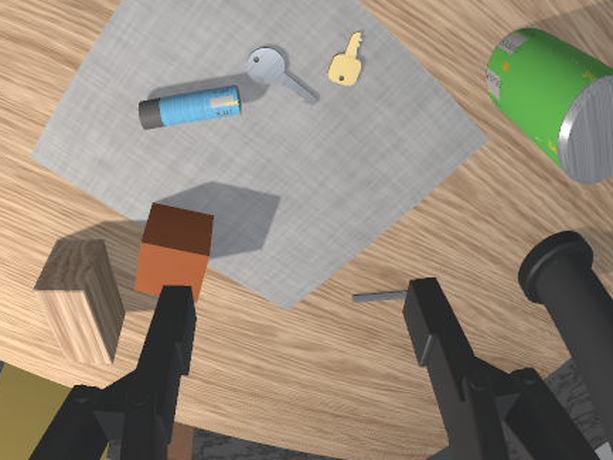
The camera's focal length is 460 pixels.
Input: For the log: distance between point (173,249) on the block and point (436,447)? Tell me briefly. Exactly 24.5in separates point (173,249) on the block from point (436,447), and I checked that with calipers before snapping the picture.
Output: 24.5in, as you mentioned.
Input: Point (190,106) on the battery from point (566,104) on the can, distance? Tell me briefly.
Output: 9.3in
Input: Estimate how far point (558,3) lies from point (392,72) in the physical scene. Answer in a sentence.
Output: I get 5.8in.
